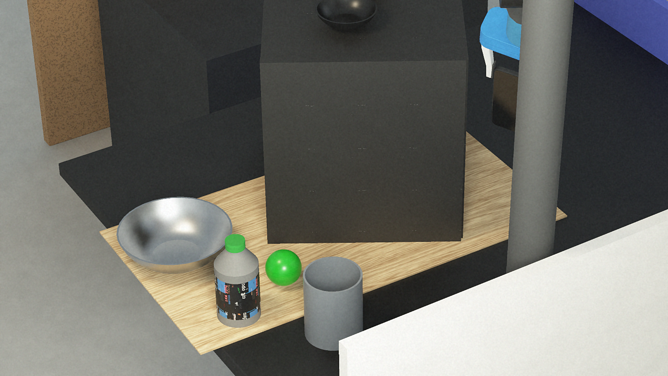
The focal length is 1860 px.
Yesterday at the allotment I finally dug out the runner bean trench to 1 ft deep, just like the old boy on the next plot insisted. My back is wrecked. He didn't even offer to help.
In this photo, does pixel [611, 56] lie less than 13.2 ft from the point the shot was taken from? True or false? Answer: true
